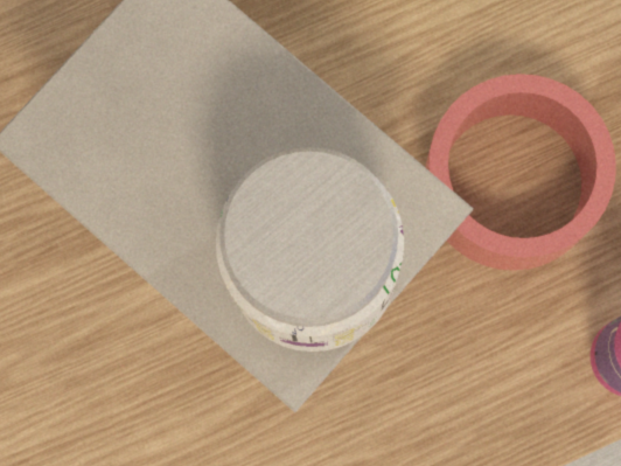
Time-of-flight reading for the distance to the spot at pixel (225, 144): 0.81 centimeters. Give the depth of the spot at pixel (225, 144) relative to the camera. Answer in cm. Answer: 0.81 centimeters can't be right. It looks like about 65 centimeters.
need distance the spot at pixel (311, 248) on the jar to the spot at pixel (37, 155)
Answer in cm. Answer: 16.5 centimeters
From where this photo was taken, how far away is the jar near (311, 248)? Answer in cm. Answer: 54.4 centimeters
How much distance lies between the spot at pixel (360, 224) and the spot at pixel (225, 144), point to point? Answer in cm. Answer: 12.4 centimeters
